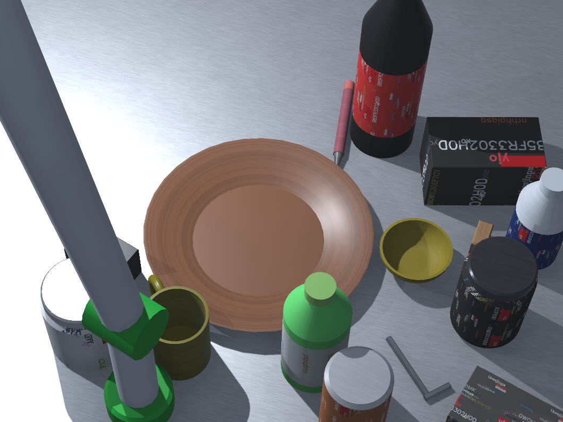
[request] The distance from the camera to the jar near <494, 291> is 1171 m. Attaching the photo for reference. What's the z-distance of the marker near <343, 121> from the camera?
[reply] Maybe 1414 mm.
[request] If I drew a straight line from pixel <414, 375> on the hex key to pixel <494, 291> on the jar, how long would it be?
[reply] 133 mm or so.
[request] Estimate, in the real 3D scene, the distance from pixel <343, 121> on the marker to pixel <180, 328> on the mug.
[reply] Close to 331 mm.
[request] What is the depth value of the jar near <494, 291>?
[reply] It looks closer to 1171 mm, so I'd double-check that 1171 m.
